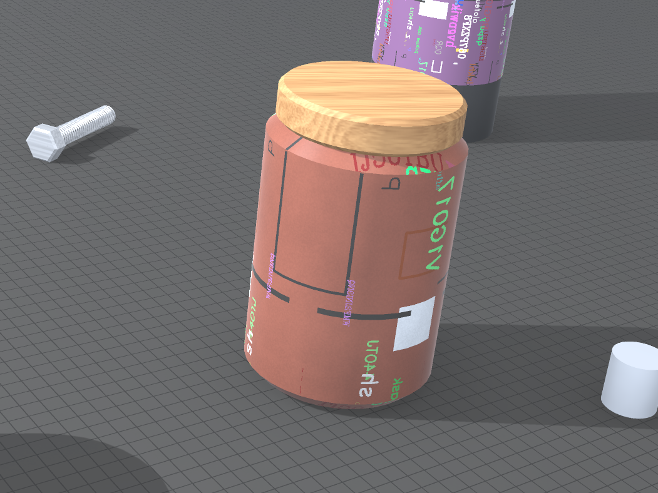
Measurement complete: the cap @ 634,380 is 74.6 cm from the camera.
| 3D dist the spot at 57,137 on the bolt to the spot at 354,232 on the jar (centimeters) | 40.5 |
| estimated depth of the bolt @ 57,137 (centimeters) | 100.5 |
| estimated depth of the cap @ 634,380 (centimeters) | 74.6 |
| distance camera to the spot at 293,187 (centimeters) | 68 |
